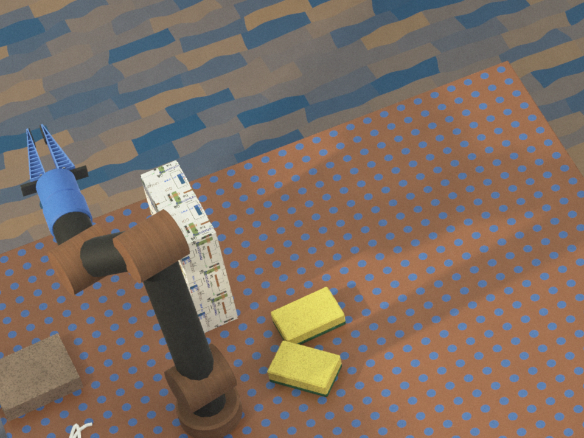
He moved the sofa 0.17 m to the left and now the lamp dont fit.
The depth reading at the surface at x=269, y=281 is 3.32 m.
